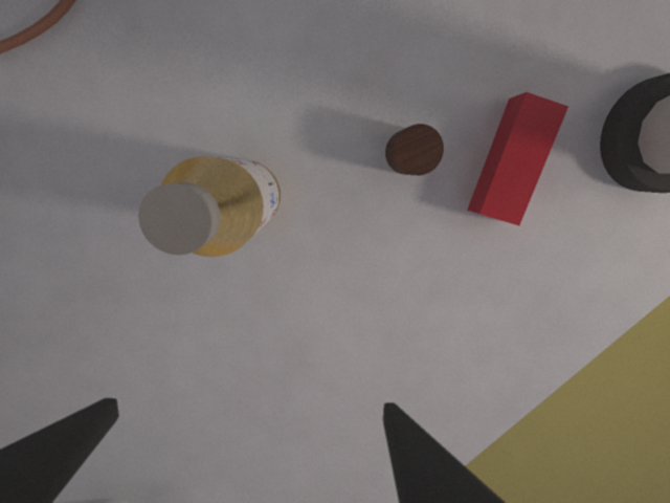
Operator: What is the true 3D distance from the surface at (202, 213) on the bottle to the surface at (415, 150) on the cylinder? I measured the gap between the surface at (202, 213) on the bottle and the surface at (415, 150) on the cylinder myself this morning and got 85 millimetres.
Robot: 85 millimetres
